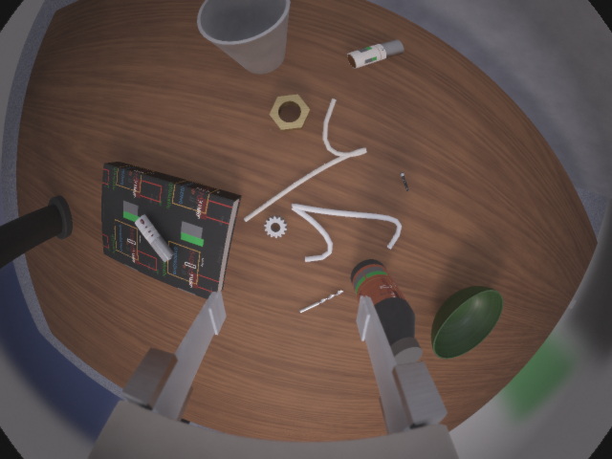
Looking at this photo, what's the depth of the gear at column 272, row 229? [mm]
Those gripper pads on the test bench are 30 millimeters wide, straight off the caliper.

278 millimeters

